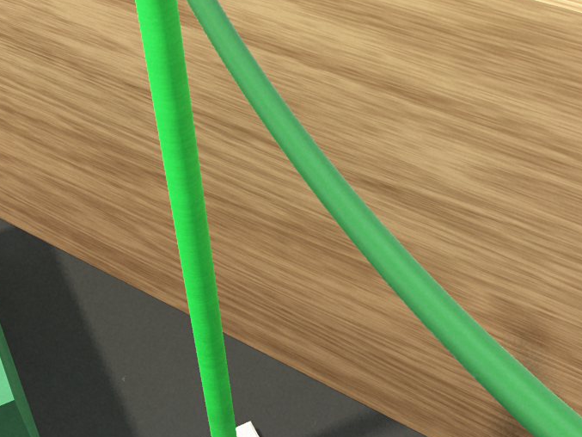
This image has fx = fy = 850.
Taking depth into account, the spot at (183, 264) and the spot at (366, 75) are 22.6 cm apart.
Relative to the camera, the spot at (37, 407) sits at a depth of 66.7 cm.
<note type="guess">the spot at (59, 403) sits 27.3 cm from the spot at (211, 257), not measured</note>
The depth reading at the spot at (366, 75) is 60.3 cm.
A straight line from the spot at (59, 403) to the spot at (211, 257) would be 28.2 cm long.
